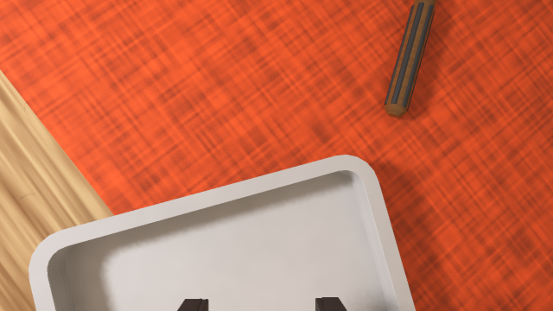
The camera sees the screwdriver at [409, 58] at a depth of 8 inches.
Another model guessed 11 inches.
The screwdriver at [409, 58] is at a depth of 8 inches.
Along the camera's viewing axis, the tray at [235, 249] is 8 inches out.
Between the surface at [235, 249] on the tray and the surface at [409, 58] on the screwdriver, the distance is 6 inches.
